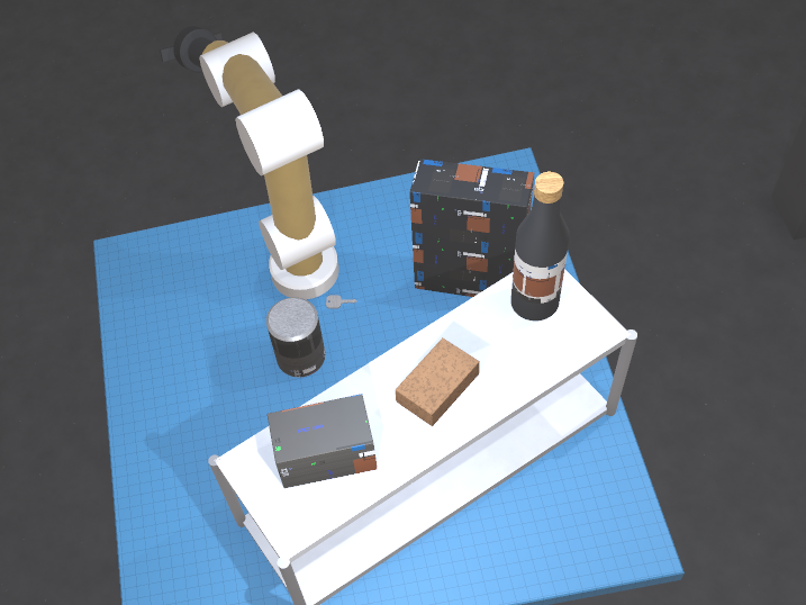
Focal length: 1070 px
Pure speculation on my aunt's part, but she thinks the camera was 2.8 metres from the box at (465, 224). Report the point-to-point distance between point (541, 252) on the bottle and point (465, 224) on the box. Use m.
Around 0.25 metres
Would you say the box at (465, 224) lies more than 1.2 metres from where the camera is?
Yes
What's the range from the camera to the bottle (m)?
Around 1.22 metres
